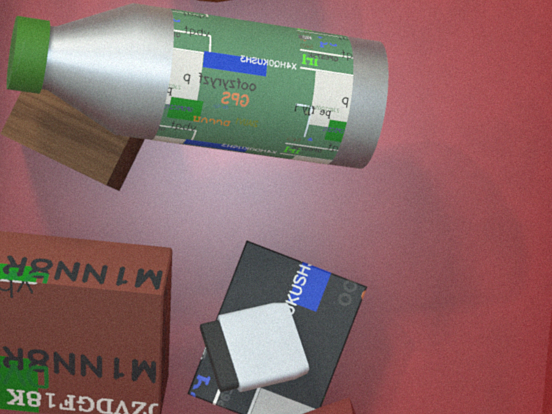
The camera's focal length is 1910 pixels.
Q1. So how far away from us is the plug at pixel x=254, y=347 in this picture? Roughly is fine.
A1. I'd estimate 0.81 m.

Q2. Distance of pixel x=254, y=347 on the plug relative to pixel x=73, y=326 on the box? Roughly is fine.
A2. 0.08 m or so.

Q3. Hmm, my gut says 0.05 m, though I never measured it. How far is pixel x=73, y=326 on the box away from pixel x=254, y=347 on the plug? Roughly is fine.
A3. About 0.08 m apart.

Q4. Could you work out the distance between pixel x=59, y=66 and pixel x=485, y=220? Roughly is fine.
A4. Roughly 0.21 m.

